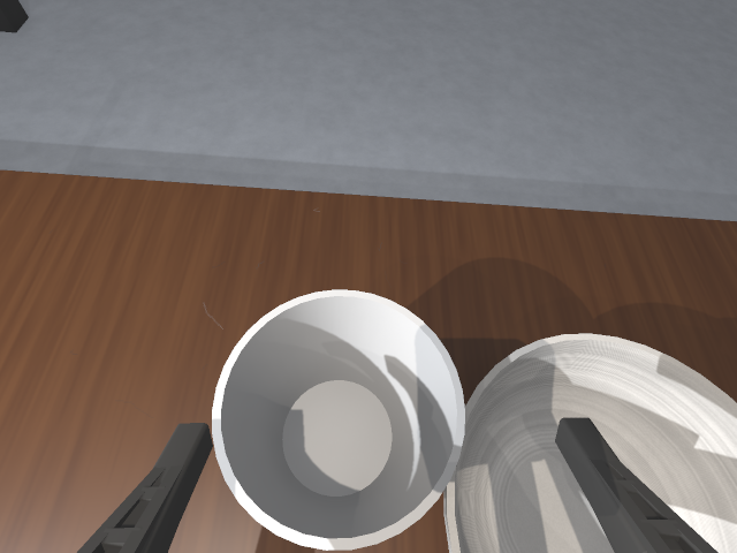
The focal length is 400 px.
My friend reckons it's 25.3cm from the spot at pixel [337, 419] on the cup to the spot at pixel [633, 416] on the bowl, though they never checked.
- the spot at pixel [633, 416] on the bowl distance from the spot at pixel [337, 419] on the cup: 15.1cm
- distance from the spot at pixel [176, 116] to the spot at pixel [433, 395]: 131.8cm
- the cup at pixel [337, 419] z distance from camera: 21cm
